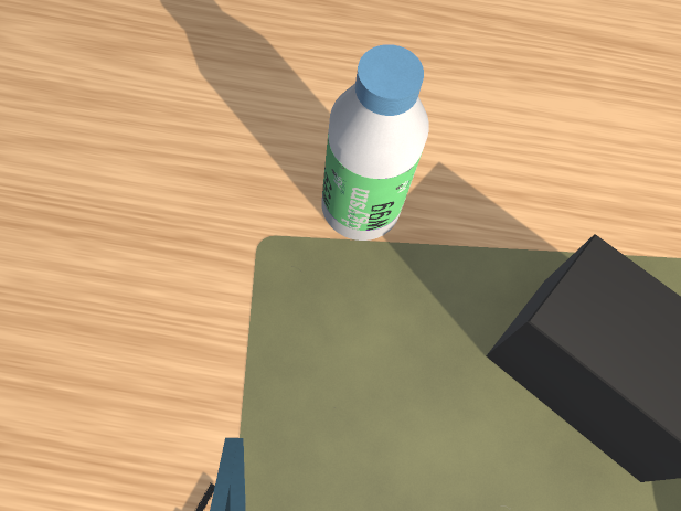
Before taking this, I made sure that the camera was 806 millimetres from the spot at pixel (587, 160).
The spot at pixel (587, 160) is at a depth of 806 millimetres.
